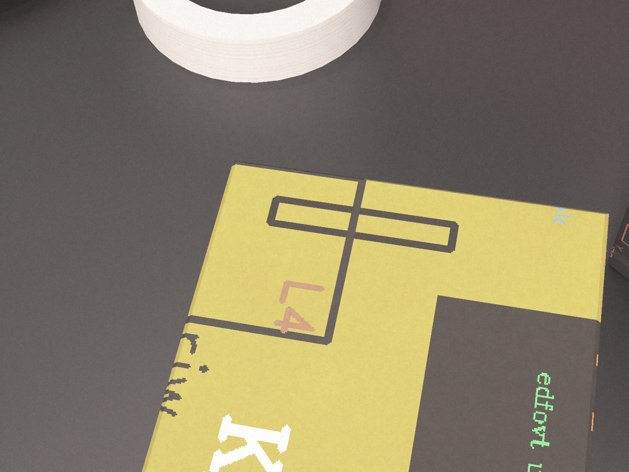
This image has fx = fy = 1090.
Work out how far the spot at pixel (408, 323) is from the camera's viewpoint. Estimated at 183 millimeters.
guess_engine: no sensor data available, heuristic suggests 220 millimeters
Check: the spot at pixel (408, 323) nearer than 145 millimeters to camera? no
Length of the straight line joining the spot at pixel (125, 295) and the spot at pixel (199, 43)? ~99 millimeters
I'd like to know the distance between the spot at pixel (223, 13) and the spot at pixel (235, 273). Around 230 millimeters, point to point.
